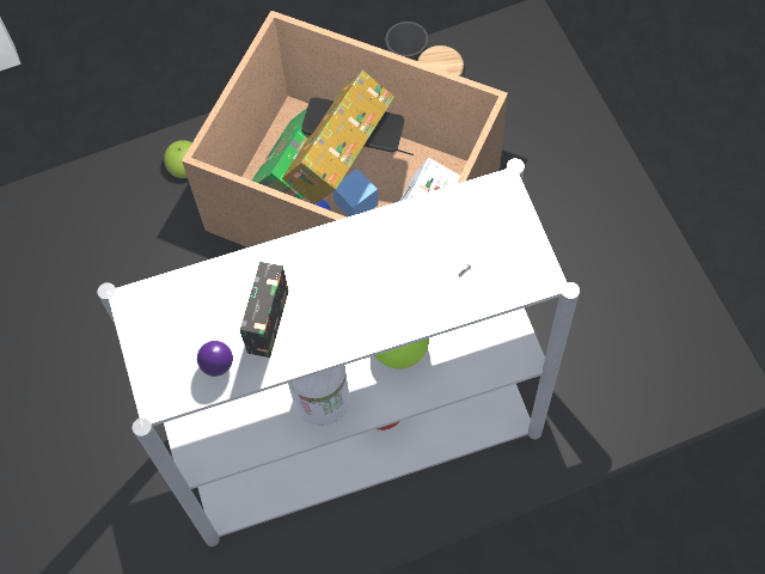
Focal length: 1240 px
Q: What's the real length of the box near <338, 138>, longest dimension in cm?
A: 21
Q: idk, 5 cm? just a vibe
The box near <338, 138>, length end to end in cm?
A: 21
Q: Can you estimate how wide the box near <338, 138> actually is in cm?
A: 7
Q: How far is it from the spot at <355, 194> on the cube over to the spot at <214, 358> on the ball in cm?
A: 70
